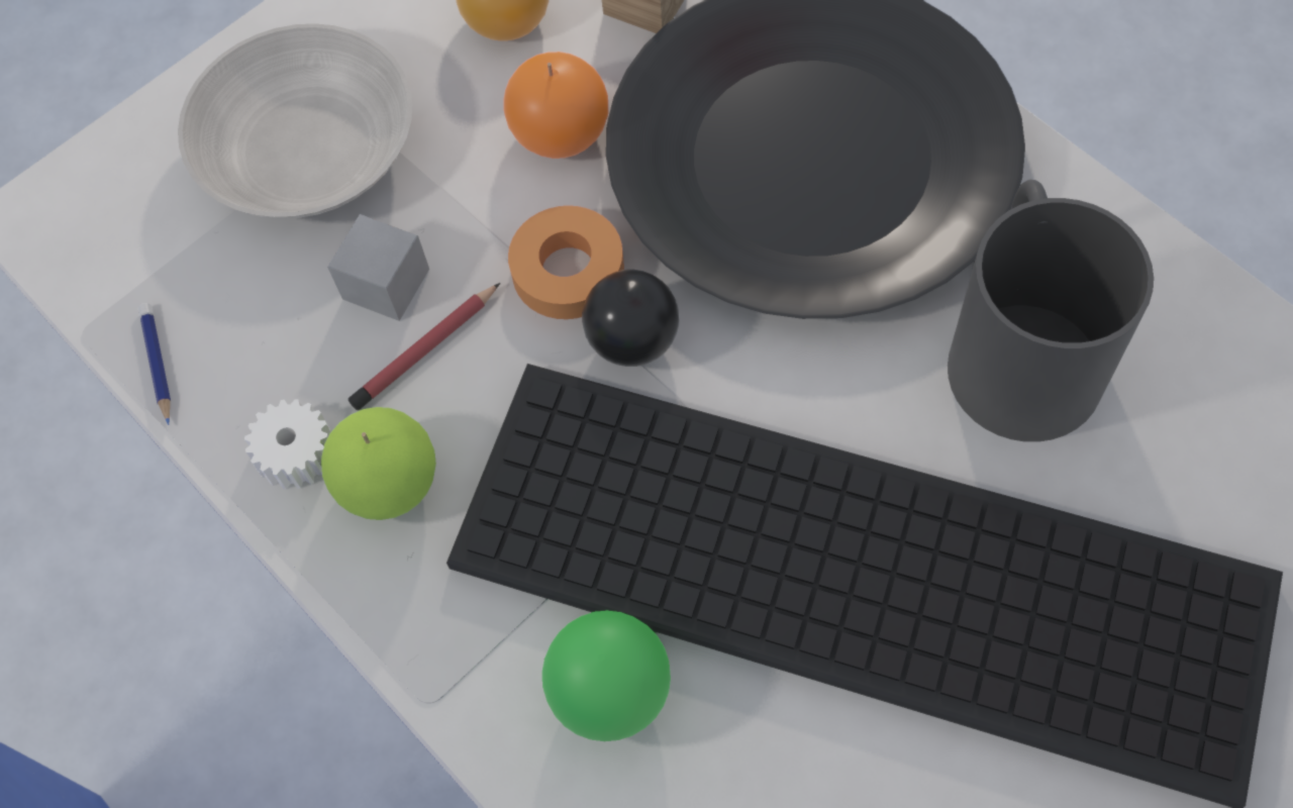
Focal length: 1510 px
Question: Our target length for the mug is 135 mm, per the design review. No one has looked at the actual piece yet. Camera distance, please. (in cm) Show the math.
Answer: Physical size ≈ 14.1 cm
Edges: (986, 429), (1098, 206)
Size in the image = sqrt((1098 - 986)^2 + (429 - 206)^2) = 250 px
Distance = focal length * physical size / size in the image = 1510 * 14.1 / 250 = 85.2 cm
